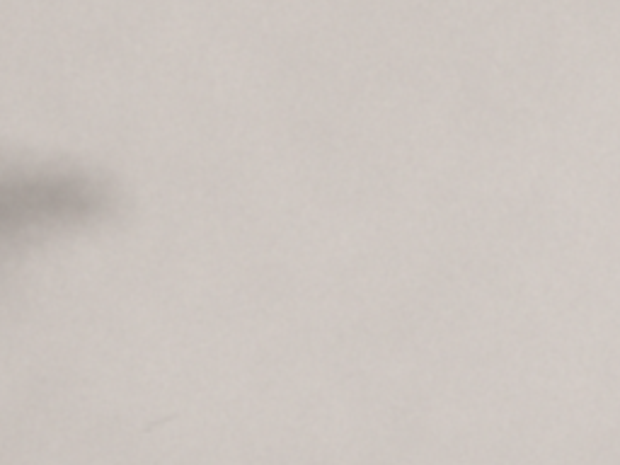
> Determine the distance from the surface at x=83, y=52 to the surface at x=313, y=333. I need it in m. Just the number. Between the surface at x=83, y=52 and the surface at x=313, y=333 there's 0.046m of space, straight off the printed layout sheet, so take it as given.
0.046
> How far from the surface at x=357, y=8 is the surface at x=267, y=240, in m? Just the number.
0.031
